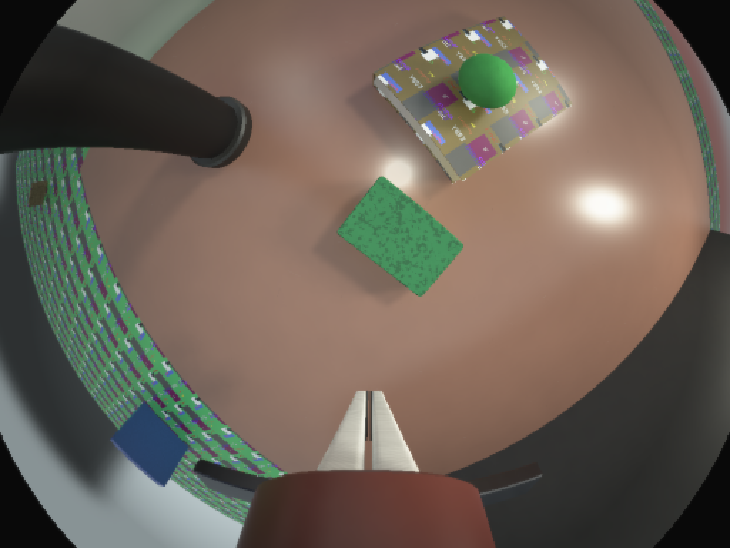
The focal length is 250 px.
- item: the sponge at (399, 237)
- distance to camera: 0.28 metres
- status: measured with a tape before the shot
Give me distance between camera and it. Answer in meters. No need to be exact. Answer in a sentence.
The depth is 0.28 metres.
